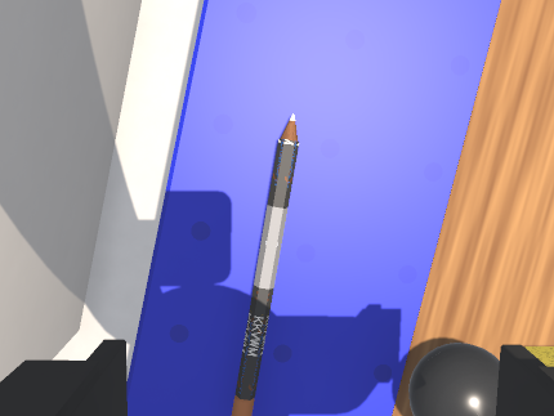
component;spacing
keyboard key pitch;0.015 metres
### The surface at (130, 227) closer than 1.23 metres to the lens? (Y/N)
Y.

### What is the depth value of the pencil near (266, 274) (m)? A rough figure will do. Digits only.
0.24

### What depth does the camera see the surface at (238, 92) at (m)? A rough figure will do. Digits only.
0.24

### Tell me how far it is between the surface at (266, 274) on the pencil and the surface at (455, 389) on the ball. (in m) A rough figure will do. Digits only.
0.09

